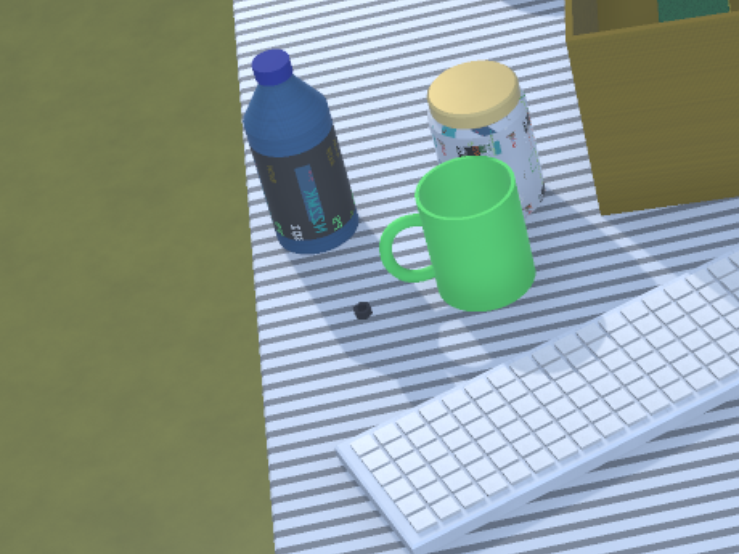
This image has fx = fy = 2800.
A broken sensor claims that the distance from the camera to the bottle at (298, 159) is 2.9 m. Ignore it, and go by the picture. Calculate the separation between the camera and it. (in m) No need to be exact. Approximately 2.2 m
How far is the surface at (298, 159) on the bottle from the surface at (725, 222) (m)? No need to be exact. Approximately 0.3 m
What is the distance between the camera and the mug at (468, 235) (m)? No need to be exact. Approximately 2.1 m
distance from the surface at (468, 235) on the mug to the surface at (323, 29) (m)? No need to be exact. Approximately 0.4 m
